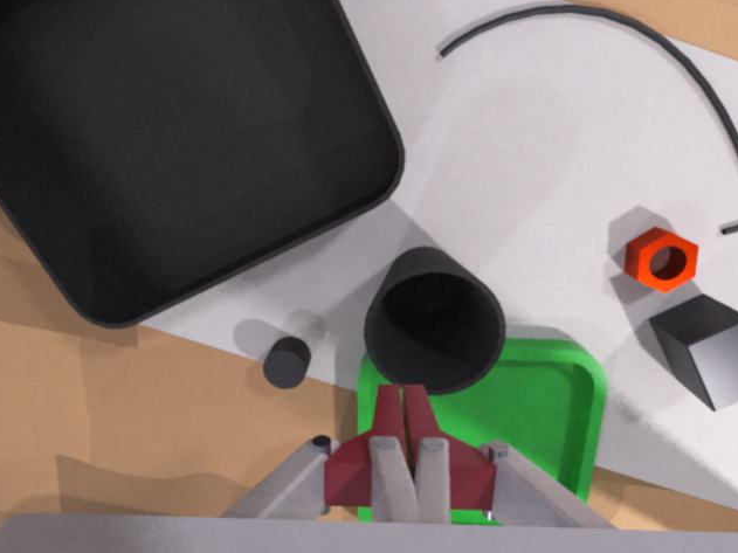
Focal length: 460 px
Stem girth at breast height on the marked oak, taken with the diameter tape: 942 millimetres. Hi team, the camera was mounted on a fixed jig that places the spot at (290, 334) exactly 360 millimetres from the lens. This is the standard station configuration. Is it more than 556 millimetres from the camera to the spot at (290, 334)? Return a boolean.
False
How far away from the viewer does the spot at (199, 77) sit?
304 millimetres
